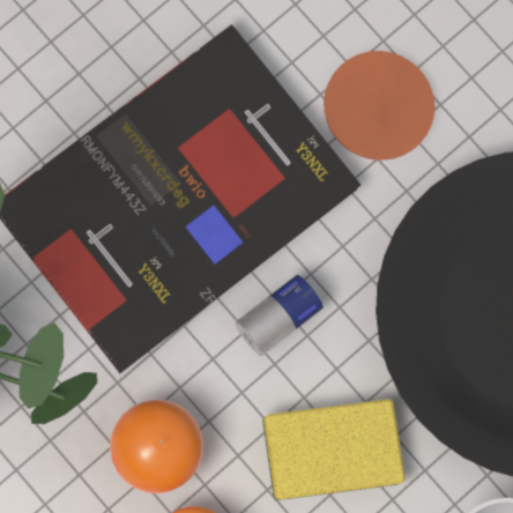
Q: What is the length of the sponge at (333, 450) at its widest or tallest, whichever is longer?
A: 0.1 m.
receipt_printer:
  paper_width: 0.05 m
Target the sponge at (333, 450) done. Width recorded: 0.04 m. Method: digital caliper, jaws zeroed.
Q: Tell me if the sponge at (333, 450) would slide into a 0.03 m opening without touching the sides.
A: No.
